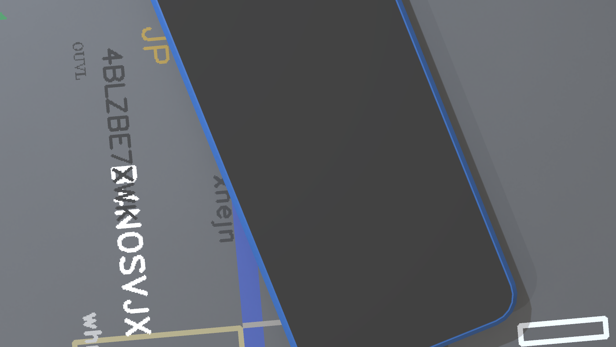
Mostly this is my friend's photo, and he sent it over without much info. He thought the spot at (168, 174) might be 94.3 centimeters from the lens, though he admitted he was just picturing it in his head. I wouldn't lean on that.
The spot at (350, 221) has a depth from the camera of 22.8 centimeters.
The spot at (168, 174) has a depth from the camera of 23.7 centimeters.
